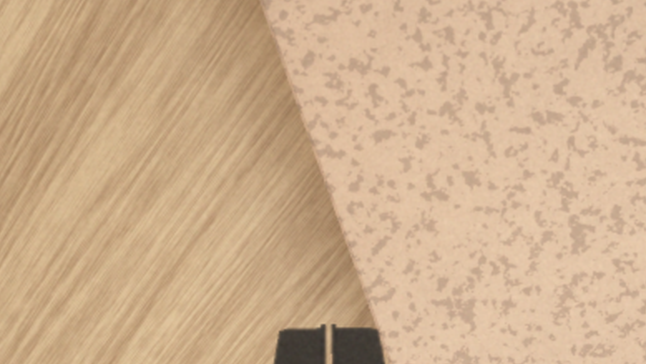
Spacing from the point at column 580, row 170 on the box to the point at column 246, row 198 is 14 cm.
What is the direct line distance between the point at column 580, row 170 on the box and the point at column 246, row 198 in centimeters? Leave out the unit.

14

